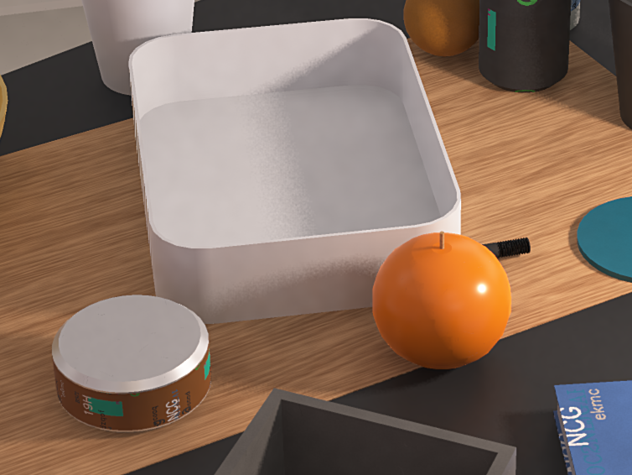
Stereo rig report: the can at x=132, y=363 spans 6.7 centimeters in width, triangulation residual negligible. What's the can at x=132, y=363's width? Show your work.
True size ≈ 6.7 cm (given)
Answer: 6.7 cm
